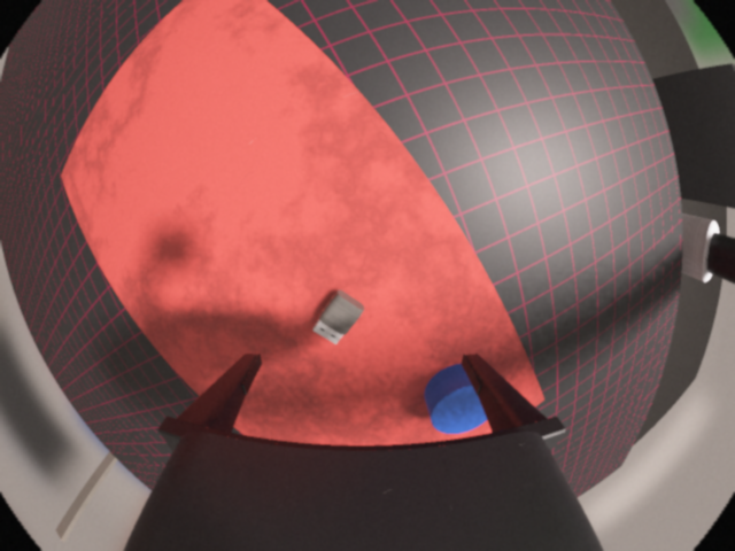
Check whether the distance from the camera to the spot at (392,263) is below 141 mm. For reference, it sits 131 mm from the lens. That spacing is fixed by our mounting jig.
Yes.
